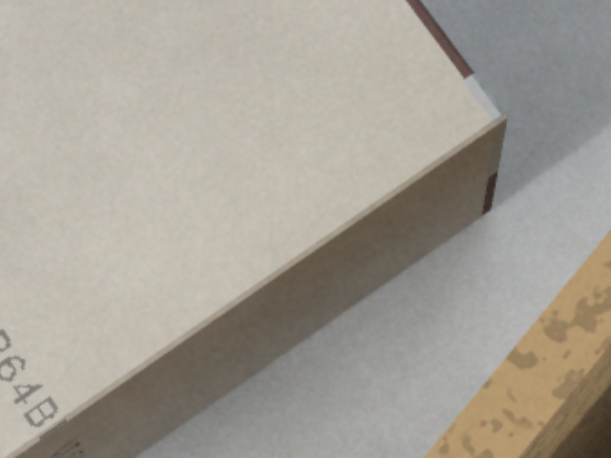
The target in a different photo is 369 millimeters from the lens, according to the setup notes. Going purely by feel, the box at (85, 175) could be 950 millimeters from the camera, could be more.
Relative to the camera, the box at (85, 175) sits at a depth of 478 millimeters.
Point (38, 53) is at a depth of 483 millimeters.
